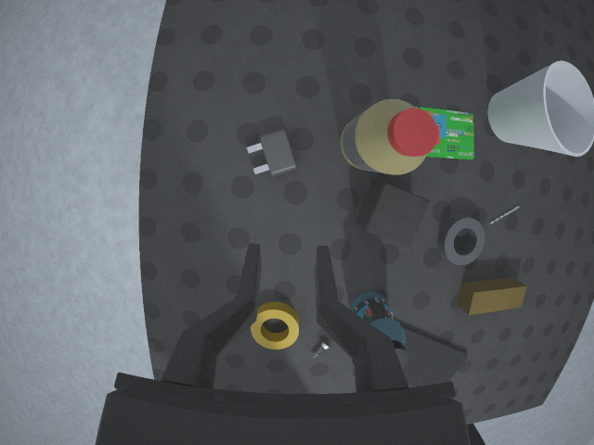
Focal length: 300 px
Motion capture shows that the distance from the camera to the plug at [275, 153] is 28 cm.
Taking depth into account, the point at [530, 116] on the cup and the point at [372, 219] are 18.4 cm apart.
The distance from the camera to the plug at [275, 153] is 28 cm.
